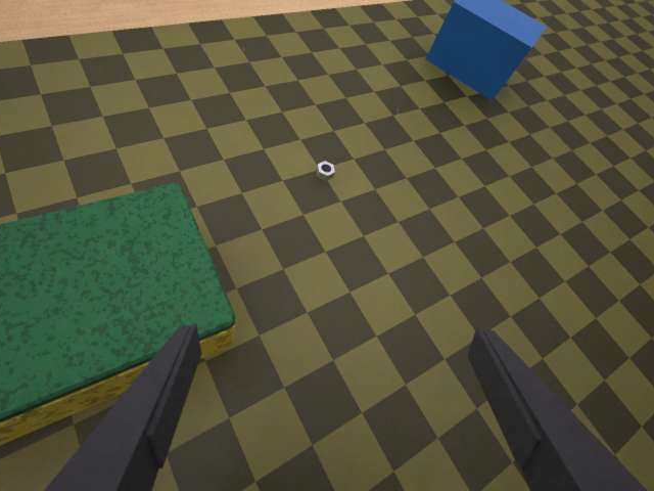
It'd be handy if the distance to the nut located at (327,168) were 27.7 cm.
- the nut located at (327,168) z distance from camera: 22.4 cm
